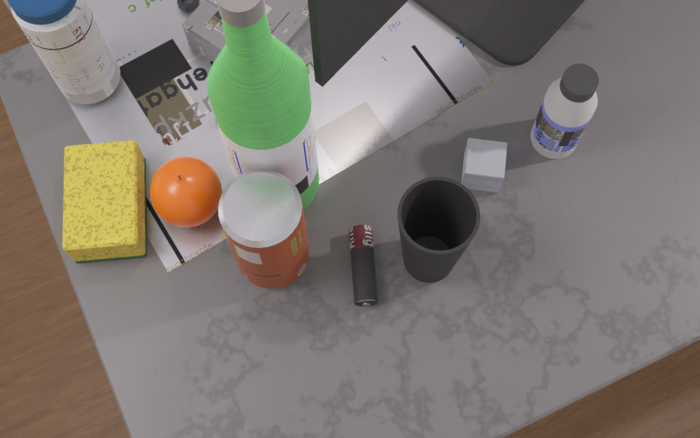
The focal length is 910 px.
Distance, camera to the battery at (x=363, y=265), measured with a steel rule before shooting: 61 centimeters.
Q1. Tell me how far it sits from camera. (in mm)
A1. 610 mm

